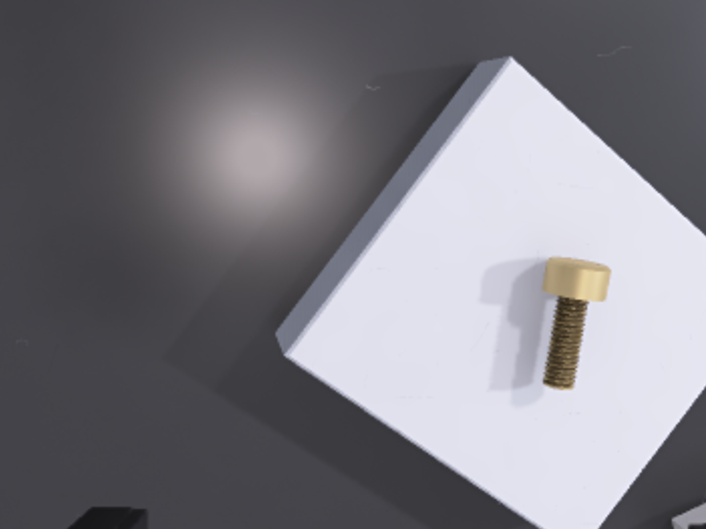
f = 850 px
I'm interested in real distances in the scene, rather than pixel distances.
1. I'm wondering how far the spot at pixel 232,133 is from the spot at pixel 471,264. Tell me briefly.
Roughly 2.6 inches.
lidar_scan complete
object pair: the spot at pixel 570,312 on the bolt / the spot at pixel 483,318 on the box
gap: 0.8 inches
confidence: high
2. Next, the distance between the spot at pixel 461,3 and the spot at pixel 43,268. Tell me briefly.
I get 4.6 inches.
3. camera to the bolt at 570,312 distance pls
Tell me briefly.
7.6 inches.
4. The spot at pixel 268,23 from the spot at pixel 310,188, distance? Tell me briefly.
Straight line: 1.5 inches.
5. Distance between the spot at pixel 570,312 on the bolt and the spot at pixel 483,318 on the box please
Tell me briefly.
I get 0.8 inches.
